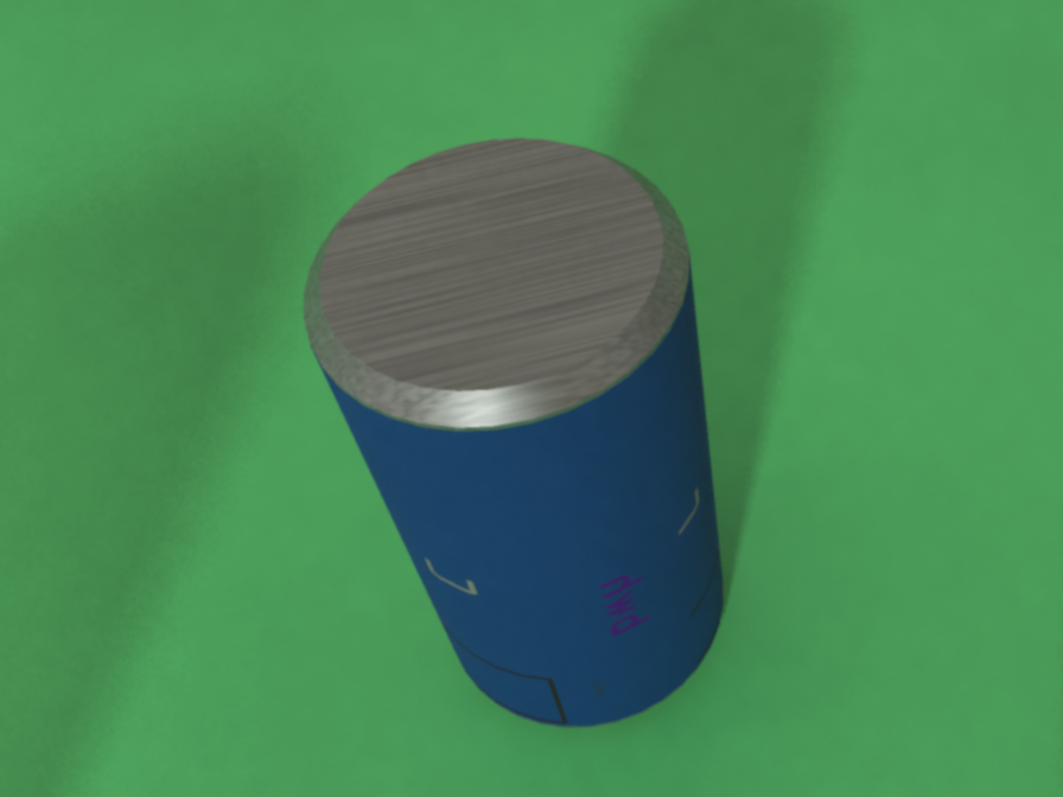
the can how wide 6.3 cm
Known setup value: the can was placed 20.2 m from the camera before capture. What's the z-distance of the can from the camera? I think there's been a mix-up: it looks like 20.2 cm, not 20.2 m.
